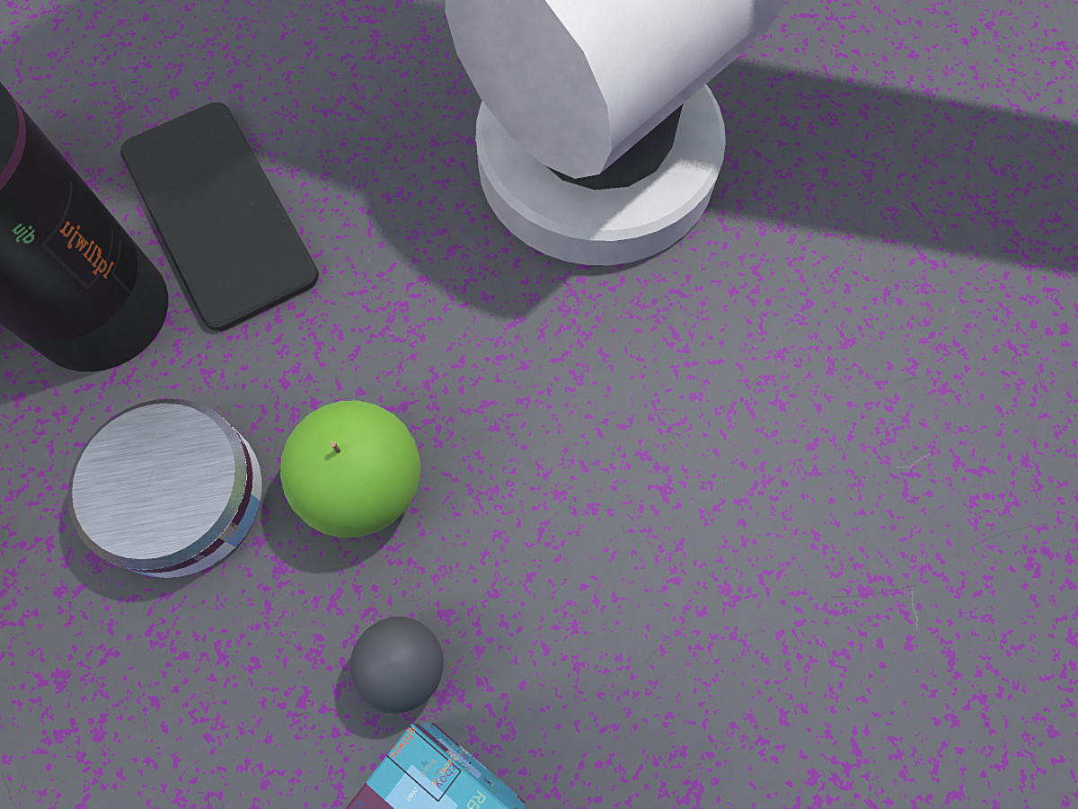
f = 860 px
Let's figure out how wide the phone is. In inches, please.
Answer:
2.7
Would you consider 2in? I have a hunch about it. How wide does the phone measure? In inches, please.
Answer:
2.7
